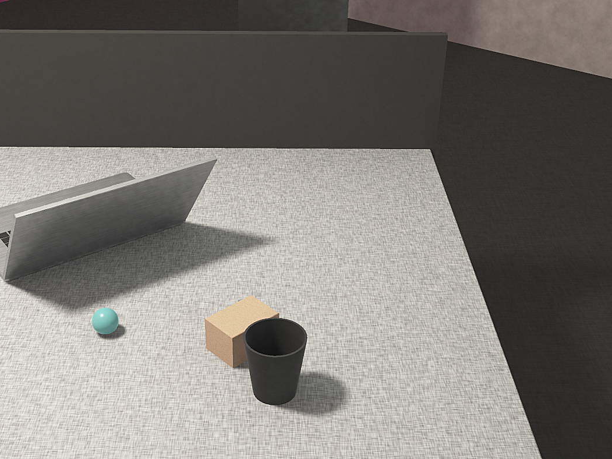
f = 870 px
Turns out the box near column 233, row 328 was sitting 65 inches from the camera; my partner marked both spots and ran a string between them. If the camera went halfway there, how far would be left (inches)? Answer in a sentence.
Going by the figure you gave, it's 32.5 inches.
